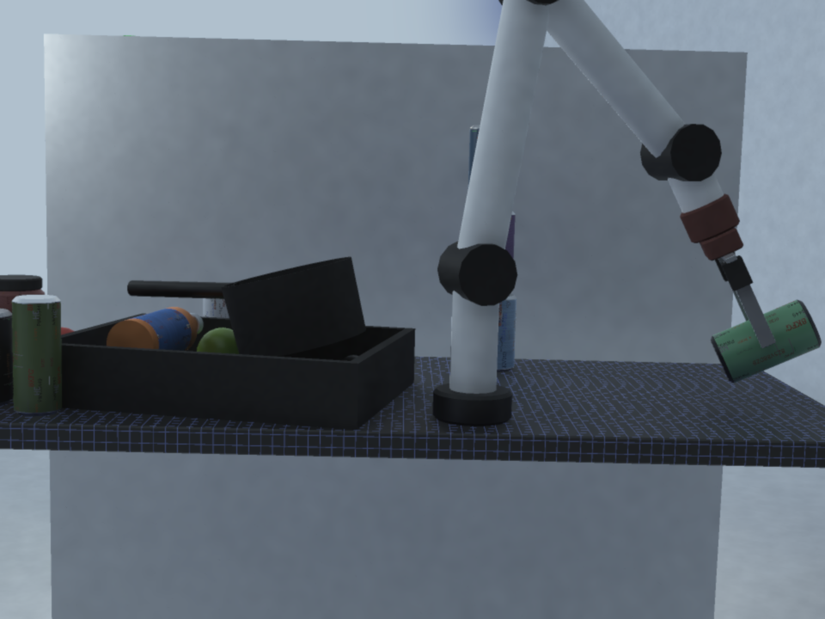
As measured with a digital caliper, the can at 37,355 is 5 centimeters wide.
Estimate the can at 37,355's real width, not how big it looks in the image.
5 centimeters
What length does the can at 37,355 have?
approx. 13 centimeters
